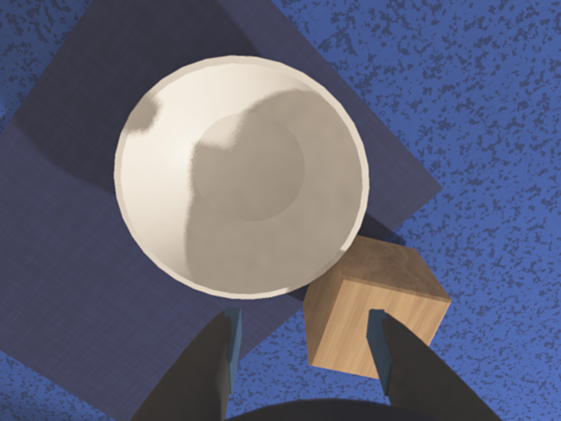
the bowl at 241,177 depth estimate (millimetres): 212
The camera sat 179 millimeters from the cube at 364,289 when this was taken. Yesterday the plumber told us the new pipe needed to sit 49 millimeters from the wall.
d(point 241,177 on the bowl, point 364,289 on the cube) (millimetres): 90
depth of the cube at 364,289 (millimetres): 179
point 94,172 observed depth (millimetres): 216
